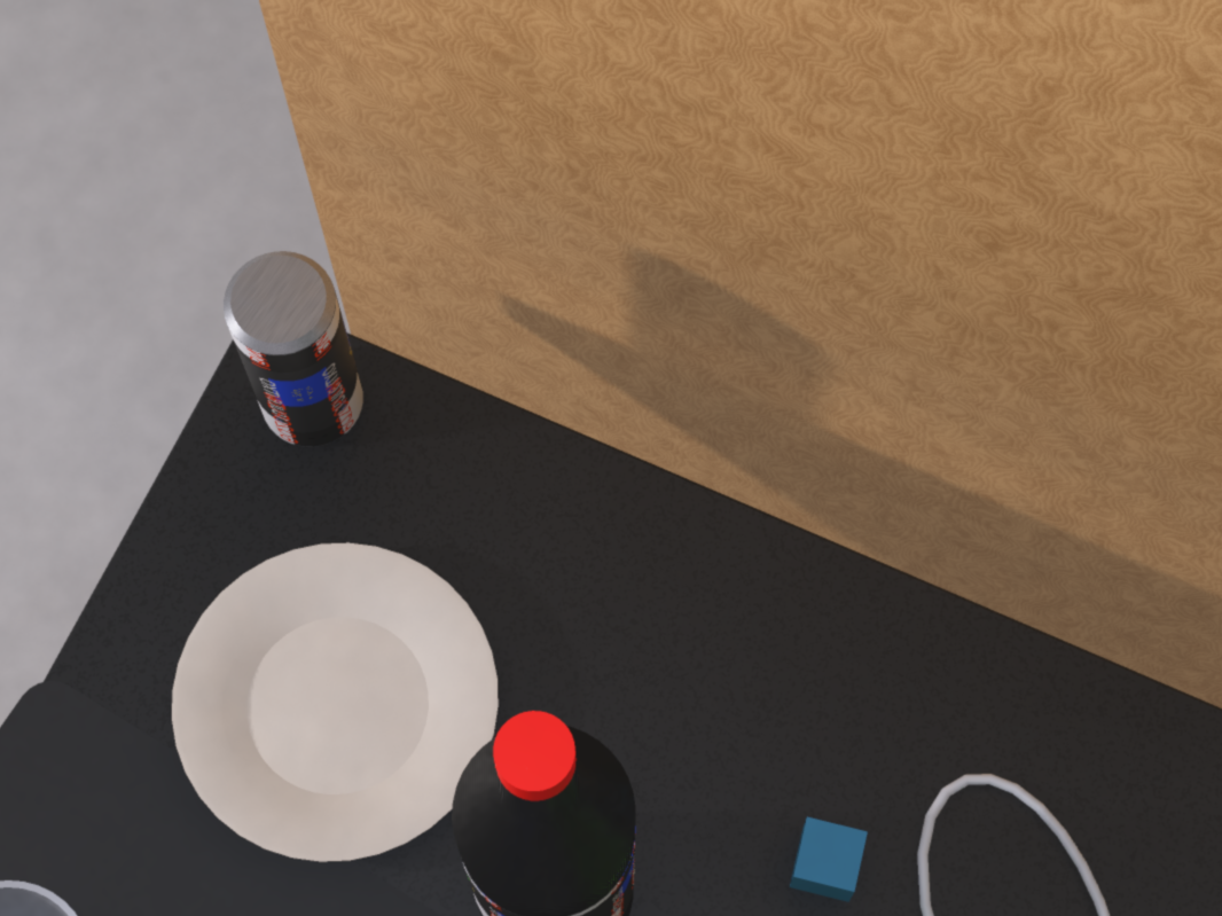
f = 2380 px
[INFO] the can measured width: 0.051 metres.
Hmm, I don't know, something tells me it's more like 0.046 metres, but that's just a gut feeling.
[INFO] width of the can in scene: 0.051 metres.
